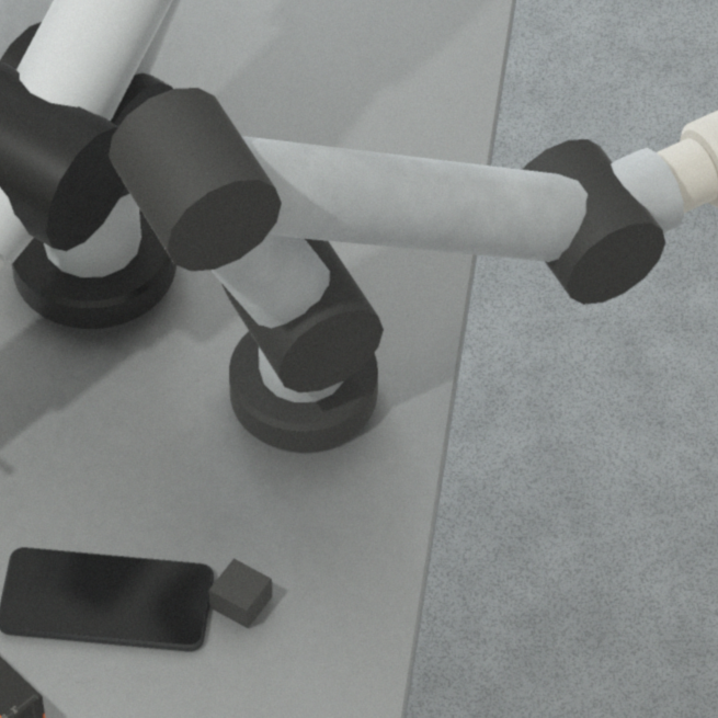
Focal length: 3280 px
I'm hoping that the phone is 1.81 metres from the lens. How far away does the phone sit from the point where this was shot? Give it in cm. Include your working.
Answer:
Physical size ≈ 15.5 cm
Edge pixels: (3, 589), (209, 608)
Size in pixels = √((209 − 3)² + (608 − 589)²) = 207 px
Depth = focal length × physical size / size in pixels = 3280 × 15.5 / 207 = 245.6 cm
